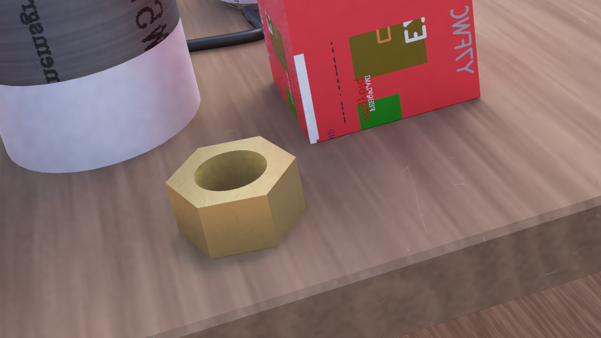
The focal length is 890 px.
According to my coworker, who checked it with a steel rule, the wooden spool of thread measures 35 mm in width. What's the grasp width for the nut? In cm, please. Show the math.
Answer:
Depth ≈ 29.7 cm
Edges: (173, 210), (301, 184)
Span in the image = sqrt((301 - 173)^2 + (210 - 184)^2) = 131 px
Actual span = depth * span in the image / focal length = 29.7 * 131 / 890 = 4.4 cm
